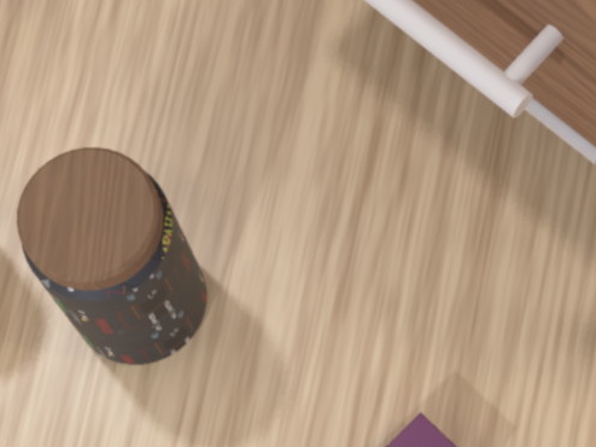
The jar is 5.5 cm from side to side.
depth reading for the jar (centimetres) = 68.2
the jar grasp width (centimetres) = 5.5
